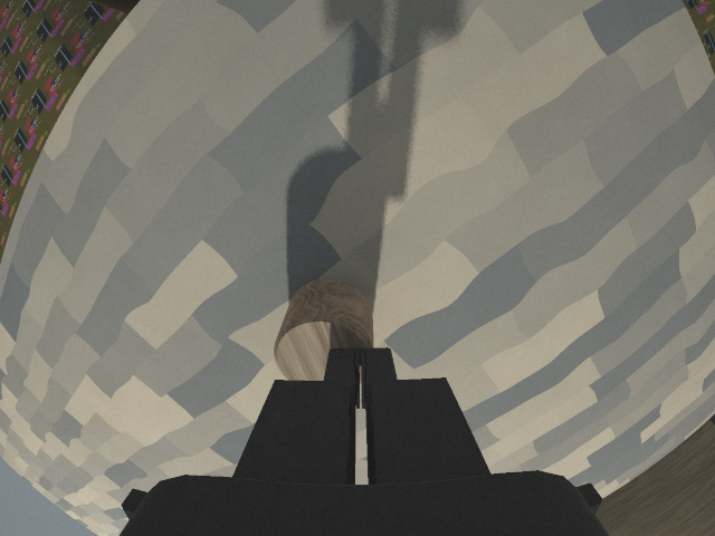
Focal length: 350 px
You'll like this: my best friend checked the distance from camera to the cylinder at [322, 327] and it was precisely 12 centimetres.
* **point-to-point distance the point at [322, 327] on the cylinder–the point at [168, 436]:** 17.4 centimetres.
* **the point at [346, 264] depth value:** 14.6 centimetres.
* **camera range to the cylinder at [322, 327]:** 12 centimetres.
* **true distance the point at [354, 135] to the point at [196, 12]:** 8.5 centimetres.
